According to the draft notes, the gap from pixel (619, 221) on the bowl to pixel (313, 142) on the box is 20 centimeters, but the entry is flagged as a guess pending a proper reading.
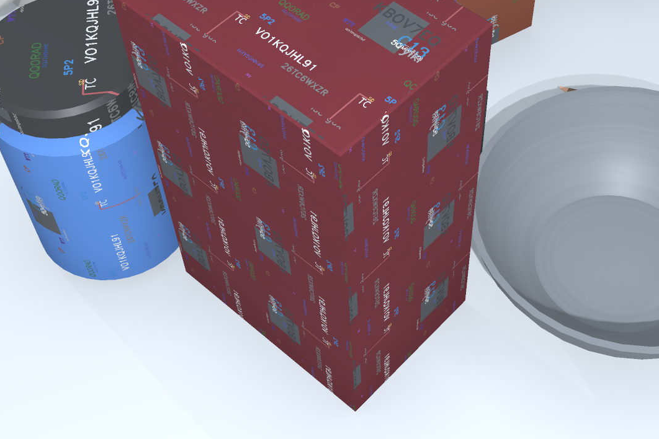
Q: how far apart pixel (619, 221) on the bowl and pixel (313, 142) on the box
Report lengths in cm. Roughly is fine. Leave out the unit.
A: 22
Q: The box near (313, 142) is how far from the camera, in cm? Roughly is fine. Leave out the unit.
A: 32
